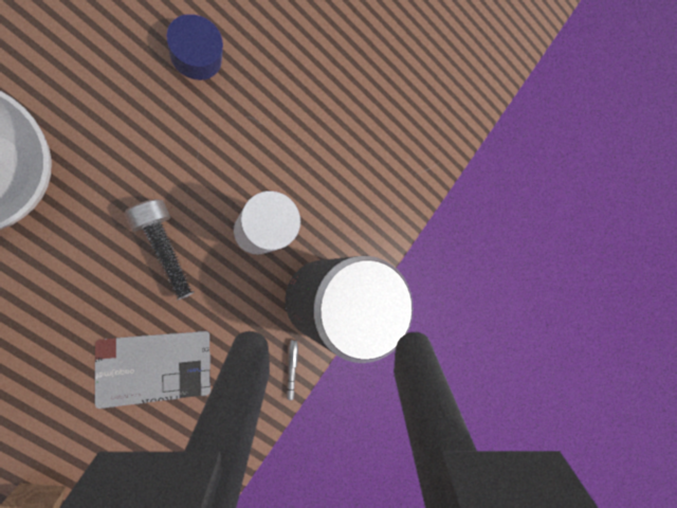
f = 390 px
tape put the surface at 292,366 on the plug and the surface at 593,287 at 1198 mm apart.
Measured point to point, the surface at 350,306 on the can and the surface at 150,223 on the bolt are 141 mm apart.
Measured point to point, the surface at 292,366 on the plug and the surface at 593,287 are 1198 mm apart.
